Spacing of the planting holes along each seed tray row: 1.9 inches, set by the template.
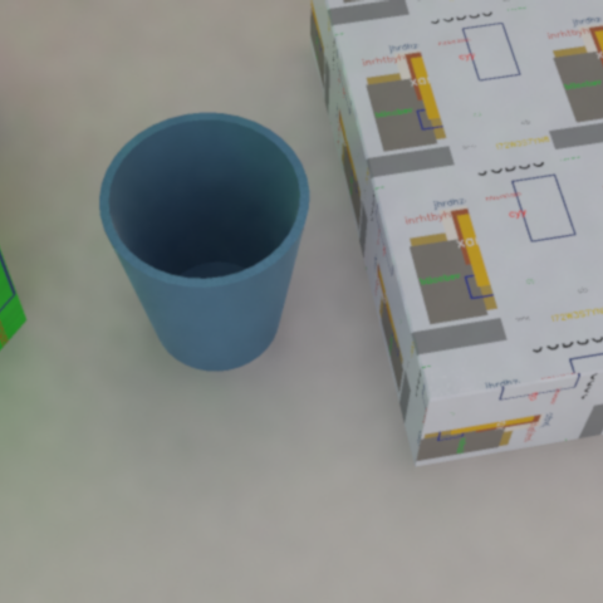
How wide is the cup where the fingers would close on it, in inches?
Somewhere near 2.4 inches.
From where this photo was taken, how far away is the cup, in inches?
The depth is 18 inches.
